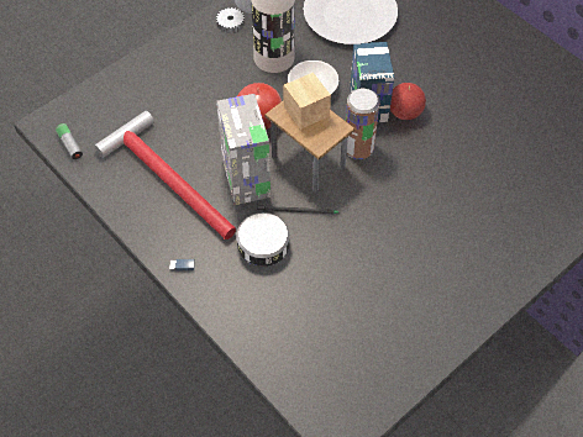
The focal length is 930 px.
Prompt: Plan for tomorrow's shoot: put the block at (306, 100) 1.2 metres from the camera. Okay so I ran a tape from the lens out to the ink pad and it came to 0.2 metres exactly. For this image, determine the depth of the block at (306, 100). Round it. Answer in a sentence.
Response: I'd estimate 1.5 metres.

